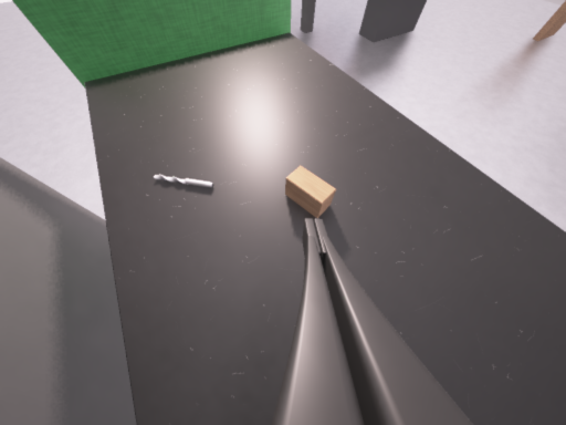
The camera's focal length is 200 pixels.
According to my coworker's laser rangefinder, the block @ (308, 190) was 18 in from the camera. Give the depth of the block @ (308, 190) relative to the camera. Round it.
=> 18 in.
